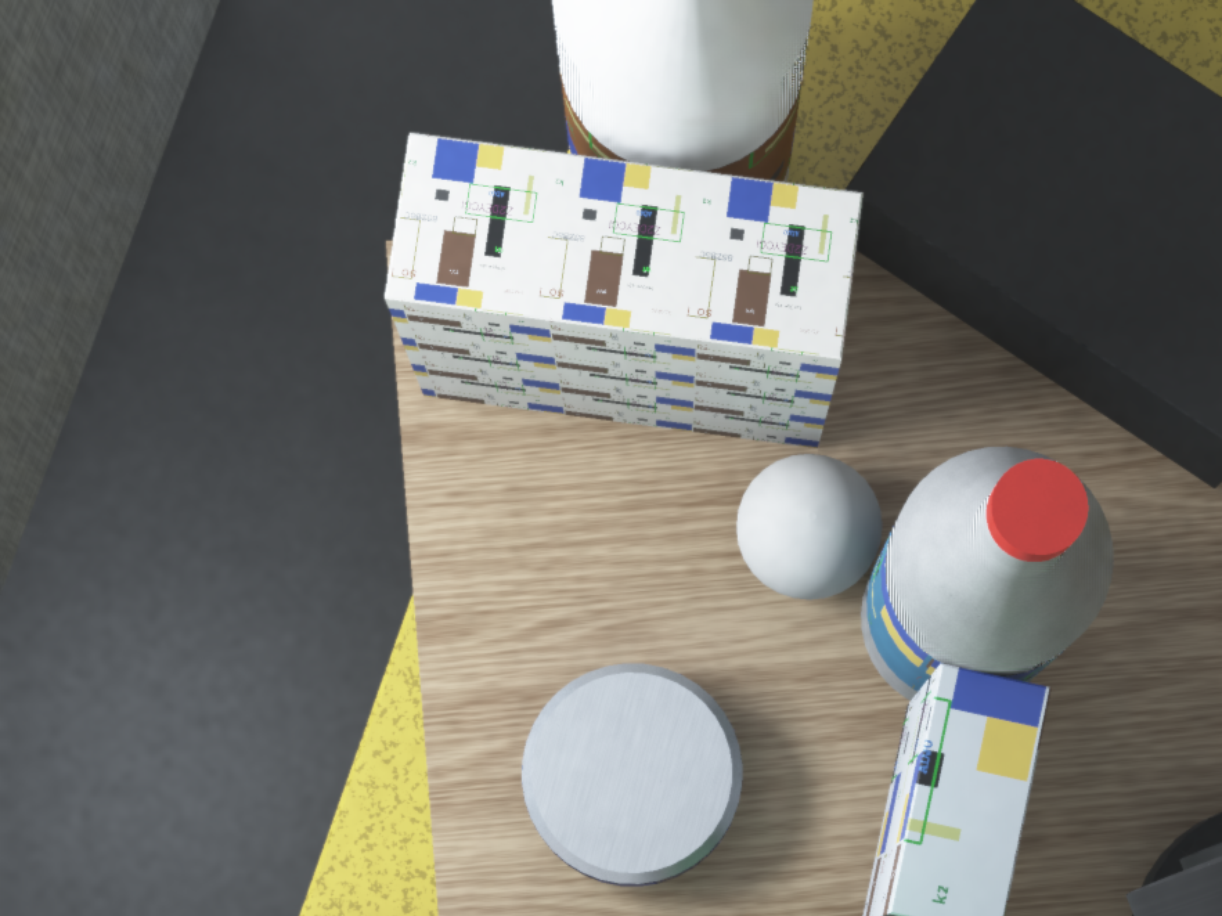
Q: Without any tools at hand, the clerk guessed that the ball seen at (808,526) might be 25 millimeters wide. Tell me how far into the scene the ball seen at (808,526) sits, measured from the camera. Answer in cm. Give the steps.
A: Actual span ~ 5.5 cm
Edge pixels: (758, 475), (860, 577)
Apparent span = sqrt((860 - 758)**2 + (577 - 475)**2) = 144 px
Focal length ~ 3370 px
Distance = focal length * actual span / apparent span = 3370 * 5.5 / 144 = 128.7 cm
